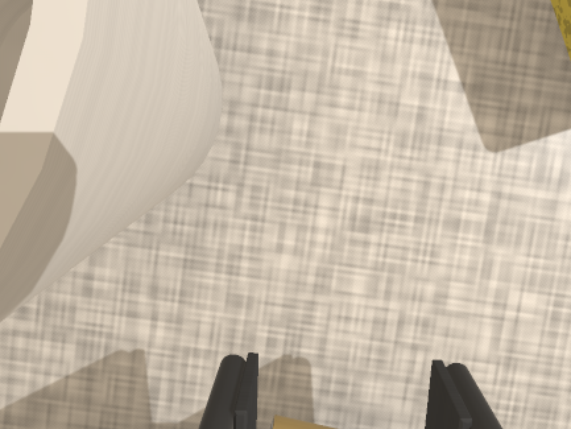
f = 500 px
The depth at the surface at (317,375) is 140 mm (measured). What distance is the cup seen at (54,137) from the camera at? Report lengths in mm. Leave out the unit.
29
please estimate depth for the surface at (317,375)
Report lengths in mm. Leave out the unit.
140
